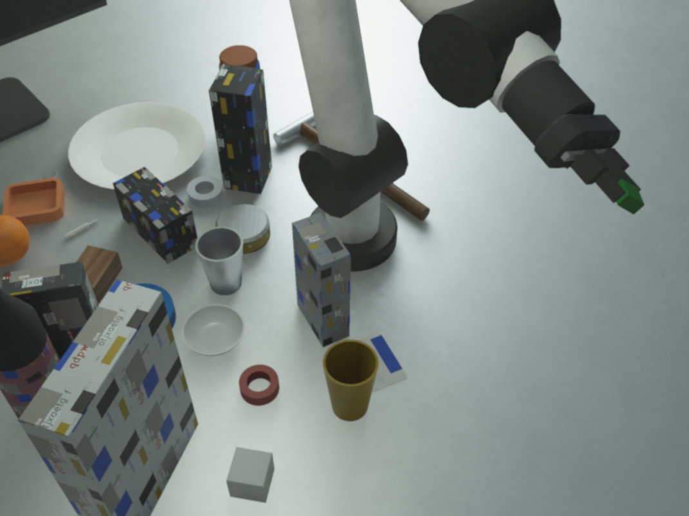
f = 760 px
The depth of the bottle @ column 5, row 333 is 84.3 centimeters.
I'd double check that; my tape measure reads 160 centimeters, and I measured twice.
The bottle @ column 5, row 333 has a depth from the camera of 160 centimeters.
